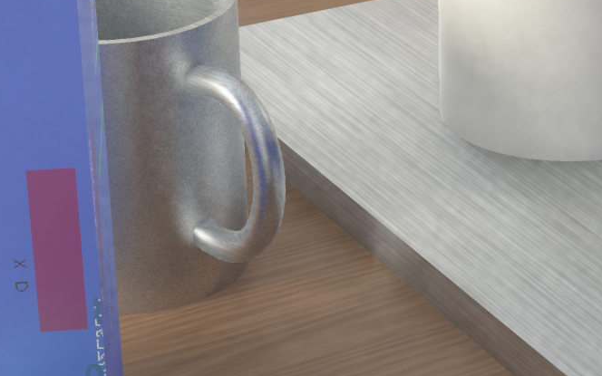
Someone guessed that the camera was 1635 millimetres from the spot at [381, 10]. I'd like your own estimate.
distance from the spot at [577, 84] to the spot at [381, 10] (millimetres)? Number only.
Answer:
168
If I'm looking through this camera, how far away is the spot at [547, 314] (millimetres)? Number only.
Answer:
721
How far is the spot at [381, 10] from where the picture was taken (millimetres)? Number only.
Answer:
961
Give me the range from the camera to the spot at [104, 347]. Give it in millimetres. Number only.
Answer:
607
